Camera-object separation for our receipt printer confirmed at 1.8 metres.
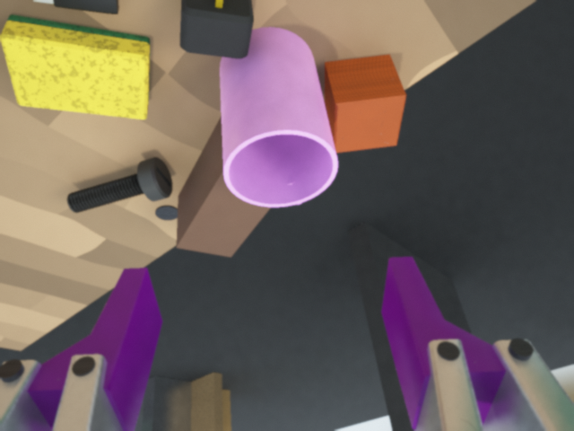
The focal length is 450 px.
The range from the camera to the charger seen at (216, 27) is 0.27 metres.
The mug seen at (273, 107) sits 0.27 metres from the camera.
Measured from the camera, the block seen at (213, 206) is 0.38 metres away.
